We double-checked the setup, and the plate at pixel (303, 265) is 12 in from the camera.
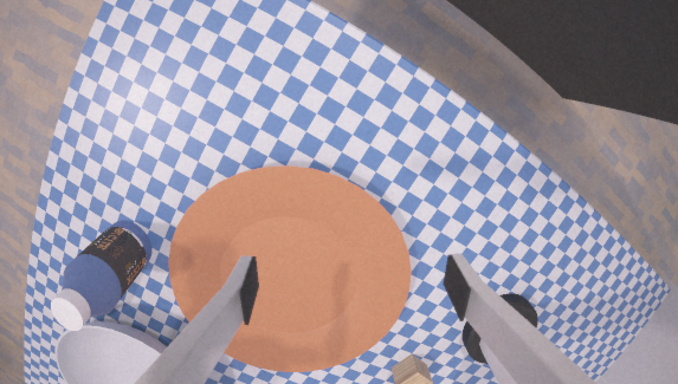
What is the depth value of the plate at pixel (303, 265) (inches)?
12
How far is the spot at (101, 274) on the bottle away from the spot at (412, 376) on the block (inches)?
11.3
